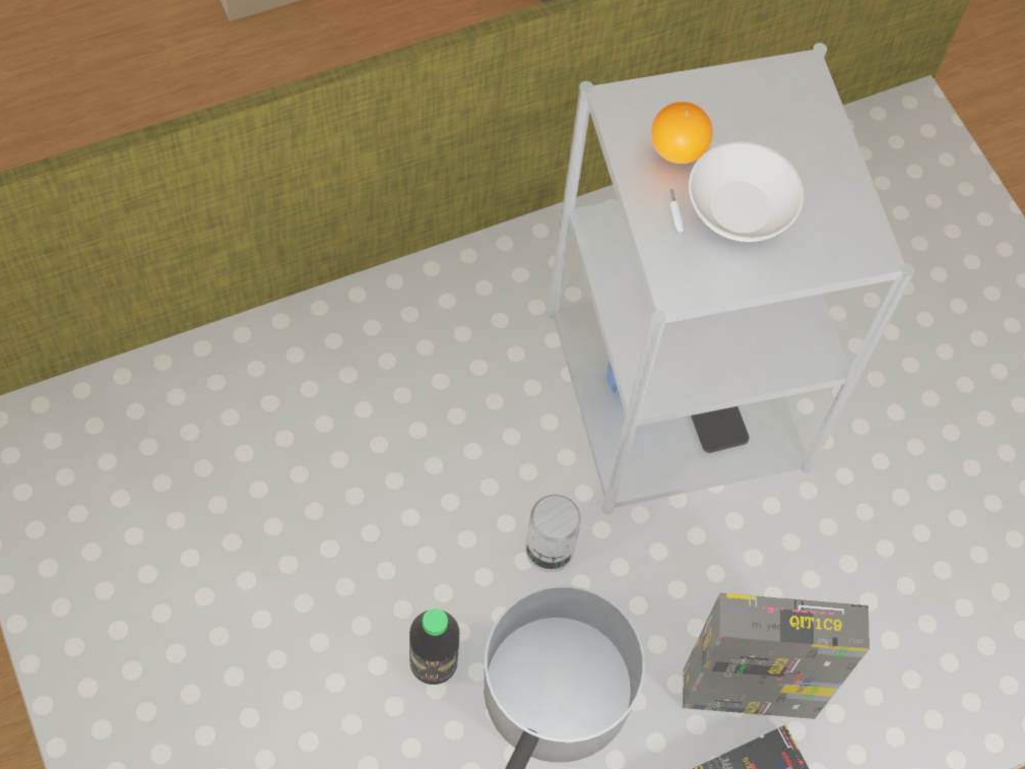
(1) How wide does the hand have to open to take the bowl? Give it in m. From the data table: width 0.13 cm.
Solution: I think there's been a mix-up: it looks like 0.13 m, not 0.13 cm.
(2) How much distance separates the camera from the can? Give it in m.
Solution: 2.18 m
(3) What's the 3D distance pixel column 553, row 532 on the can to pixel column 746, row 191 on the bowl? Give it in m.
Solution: 0.54 m
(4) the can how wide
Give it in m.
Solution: 0.06 m
